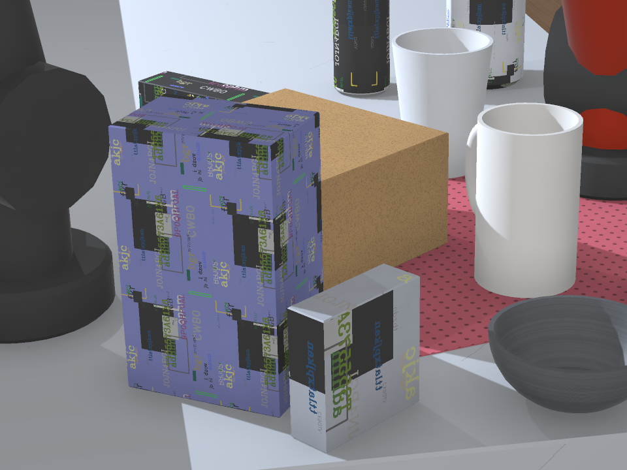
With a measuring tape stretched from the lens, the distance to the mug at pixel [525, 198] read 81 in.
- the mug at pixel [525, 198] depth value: 81 in.
